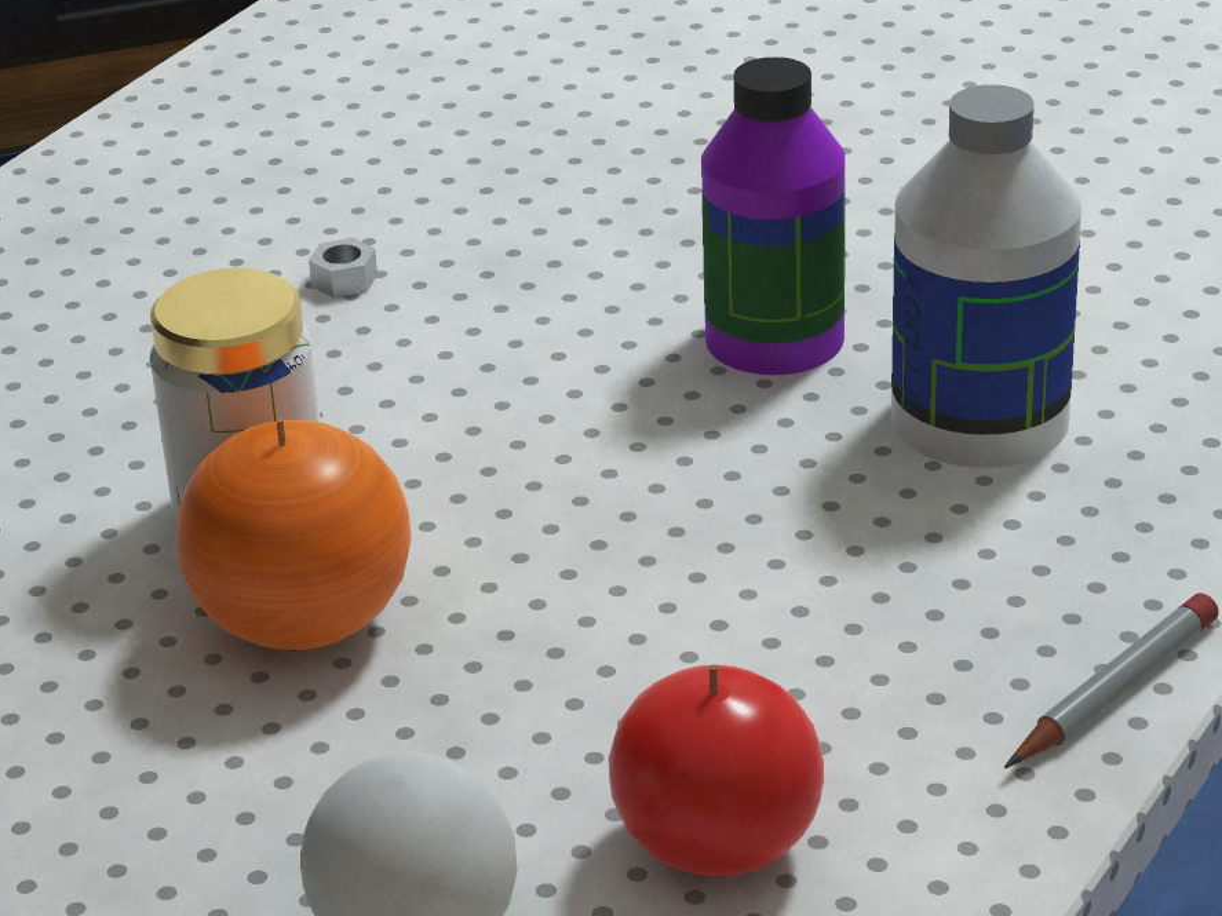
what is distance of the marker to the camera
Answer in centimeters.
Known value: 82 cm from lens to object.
82 centimeters

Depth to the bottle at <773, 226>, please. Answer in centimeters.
around 95.3 centimeters

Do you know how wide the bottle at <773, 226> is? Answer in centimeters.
around 4.7 centimeters

